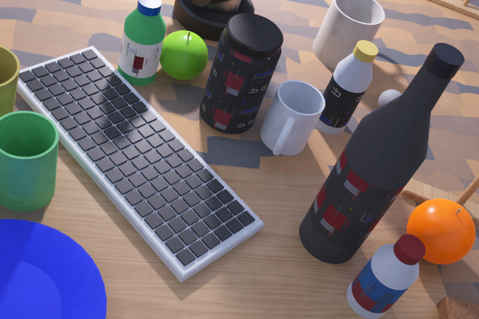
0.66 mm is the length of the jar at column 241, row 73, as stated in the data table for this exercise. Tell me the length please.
I think there's been a mix-up: it looks like 161 mm, not 0.66 mm.
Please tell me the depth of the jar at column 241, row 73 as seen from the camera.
approximately 758 mm
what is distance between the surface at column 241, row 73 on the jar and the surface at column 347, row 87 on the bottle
approximately 162 mm
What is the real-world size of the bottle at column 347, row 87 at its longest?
approximately 147 mm
